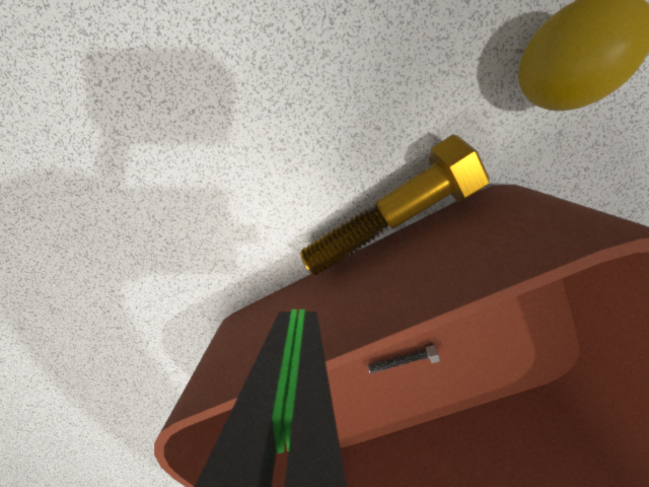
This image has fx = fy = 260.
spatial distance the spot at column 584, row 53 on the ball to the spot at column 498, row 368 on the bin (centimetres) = 21.9
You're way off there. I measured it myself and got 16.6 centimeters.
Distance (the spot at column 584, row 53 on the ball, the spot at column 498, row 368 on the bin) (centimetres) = 16.6
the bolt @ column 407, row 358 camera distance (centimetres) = 15.7
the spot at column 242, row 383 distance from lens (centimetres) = 9.7
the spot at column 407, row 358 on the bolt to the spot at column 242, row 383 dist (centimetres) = 10.1
